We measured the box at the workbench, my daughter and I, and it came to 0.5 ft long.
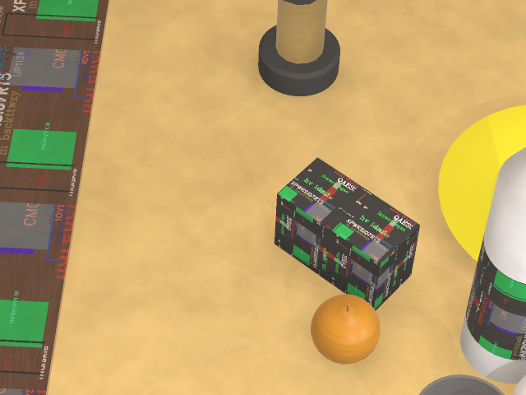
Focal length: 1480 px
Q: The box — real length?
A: 0.5 ft
